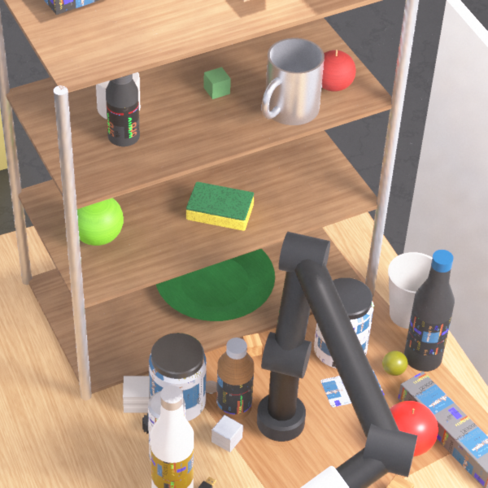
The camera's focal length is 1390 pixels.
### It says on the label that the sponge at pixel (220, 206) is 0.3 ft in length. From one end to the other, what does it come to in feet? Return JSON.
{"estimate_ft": 0.3}

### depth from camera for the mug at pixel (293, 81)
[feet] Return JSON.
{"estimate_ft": 6}

